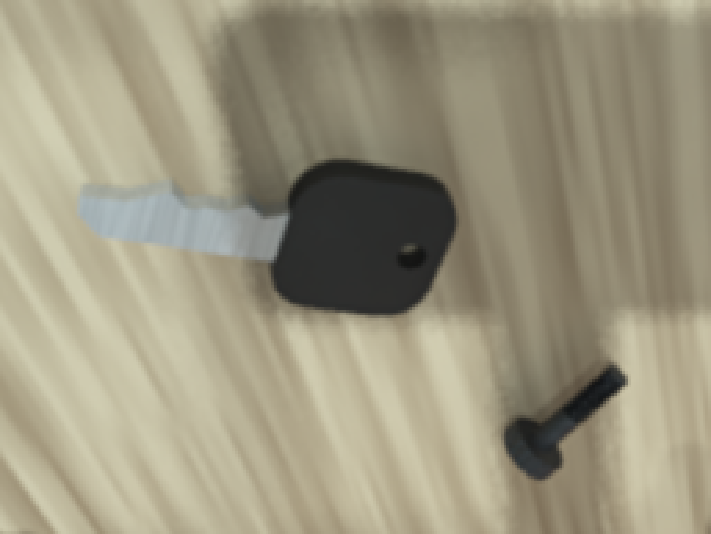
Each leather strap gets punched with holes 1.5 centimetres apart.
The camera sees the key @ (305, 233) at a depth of 14.7 centimetres.
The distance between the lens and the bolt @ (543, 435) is 17.6 centimetres.
